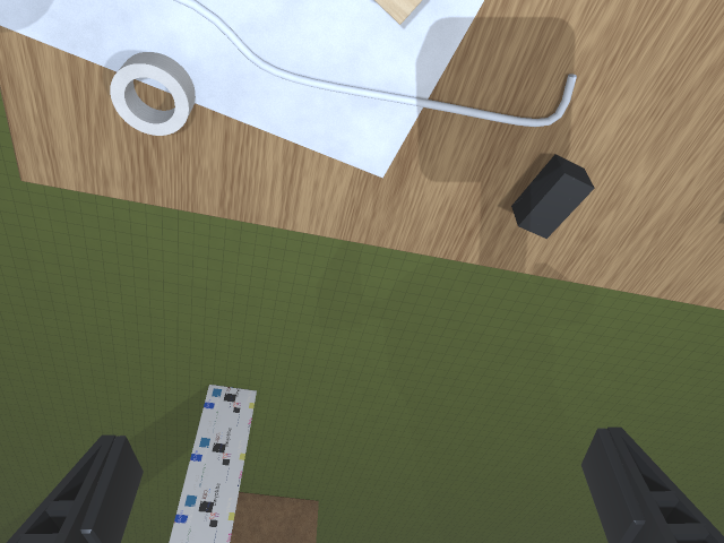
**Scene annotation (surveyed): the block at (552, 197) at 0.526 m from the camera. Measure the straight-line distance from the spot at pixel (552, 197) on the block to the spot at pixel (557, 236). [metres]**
0.09

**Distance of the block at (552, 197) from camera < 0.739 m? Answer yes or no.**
yes

